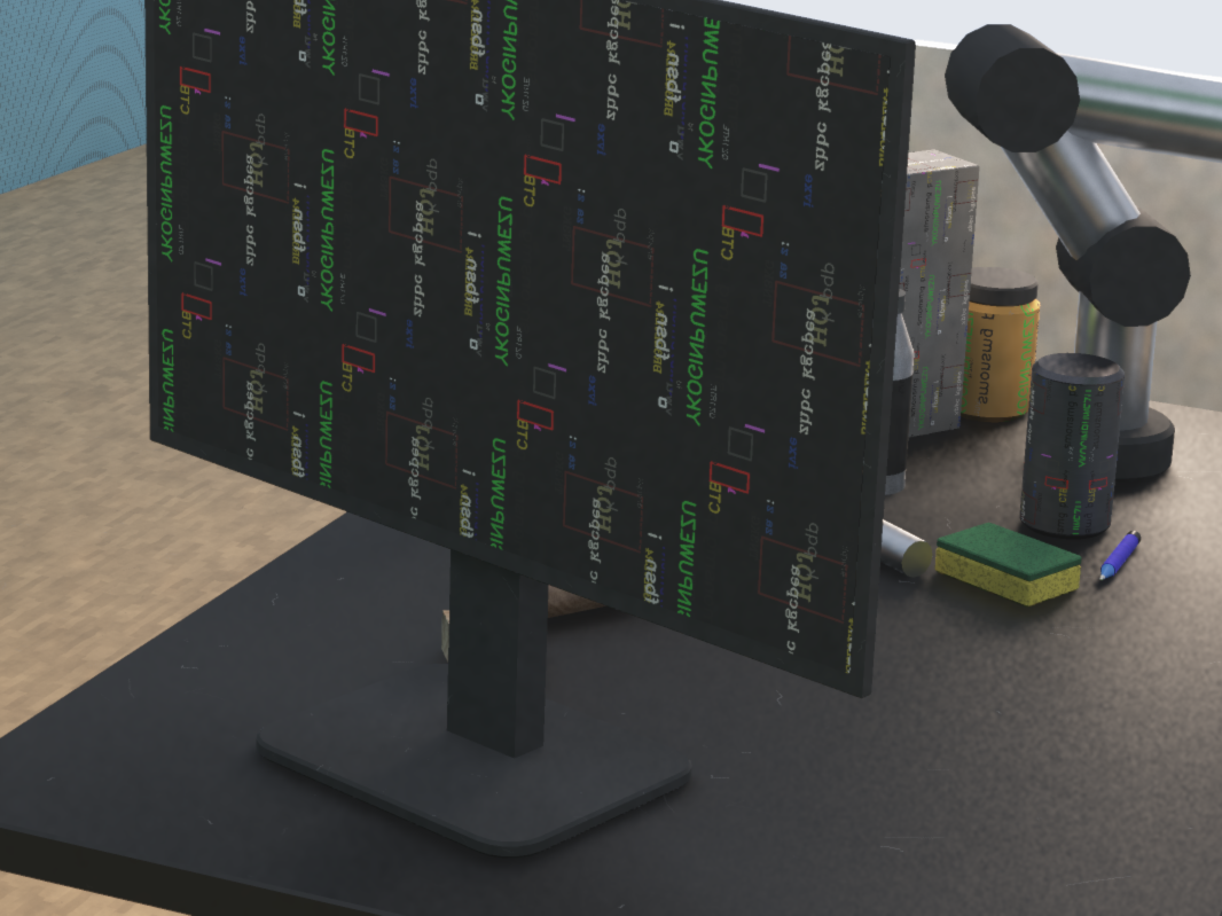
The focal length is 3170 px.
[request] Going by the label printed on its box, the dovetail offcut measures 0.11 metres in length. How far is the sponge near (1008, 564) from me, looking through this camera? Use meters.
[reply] 2.15 metres
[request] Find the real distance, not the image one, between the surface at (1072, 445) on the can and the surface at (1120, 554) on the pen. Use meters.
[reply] 0.09 metres
